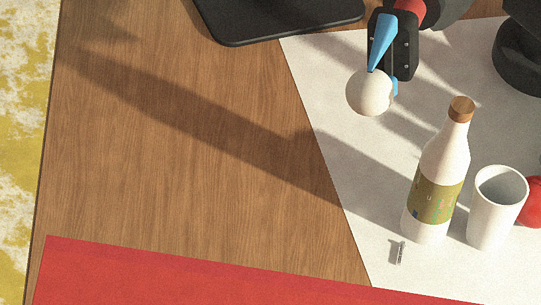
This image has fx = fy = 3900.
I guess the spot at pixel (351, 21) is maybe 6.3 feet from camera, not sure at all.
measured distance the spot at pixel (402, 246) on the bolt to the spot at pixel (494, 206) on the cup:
0.4 feet
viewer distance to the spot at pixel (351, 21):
16.7 feet
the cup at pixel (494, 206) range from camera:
15.8 feet
